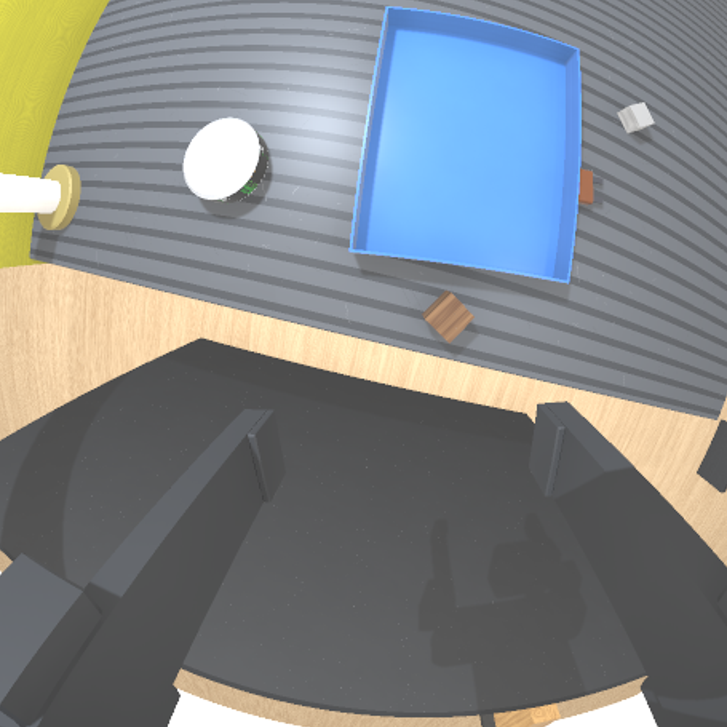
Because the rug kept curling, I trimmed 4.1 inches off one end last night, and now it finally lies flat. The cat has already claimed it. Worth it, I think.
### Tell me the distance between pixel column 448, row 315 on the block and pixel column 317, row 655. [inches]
approx 14.3 inches

